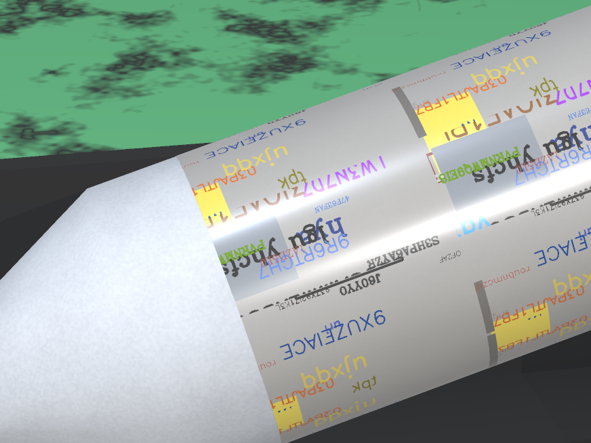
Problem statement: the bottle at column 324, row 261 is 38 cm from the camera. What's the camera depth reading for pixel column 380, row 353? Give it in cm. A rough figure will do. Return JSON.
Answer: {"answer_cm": 39}
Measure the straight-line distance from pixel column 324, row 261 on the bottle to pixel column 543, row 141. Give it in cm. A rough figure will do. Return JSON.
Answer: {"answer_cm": 4}
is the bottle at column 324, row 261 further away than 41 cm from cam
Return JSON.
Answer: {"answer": false}
